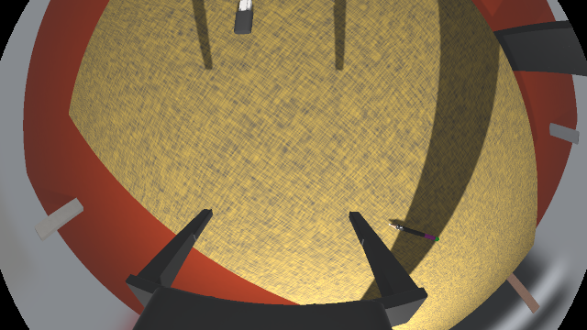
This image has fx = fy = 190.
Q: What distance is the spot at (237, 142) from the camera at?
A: 0.202 m
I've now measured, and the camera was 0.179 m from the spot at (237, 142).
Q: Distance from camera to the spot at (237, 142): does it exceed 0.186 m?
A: nope
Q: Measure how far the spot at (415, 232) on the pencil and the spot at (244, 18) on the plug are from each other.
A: 0.3 m
